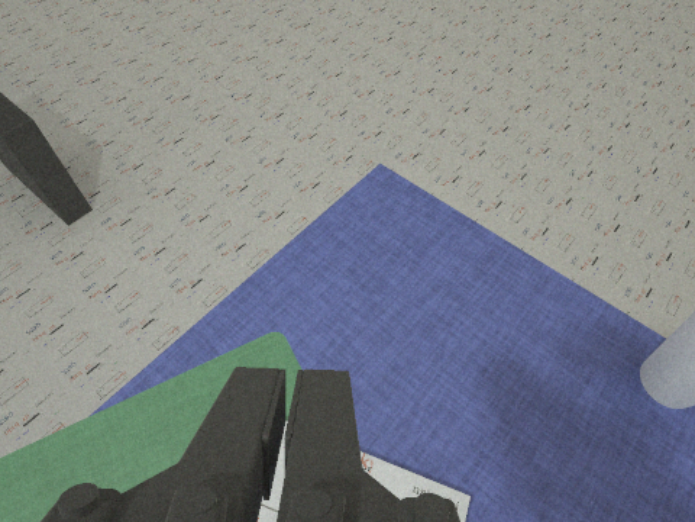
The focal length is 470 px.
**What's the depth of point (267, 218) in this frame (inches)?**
approx. 56.8 inches

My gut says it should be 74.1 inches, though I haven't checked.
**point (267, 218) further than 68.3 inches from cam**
no

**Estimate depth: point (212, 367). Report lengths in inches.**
approx. 15.9 inches

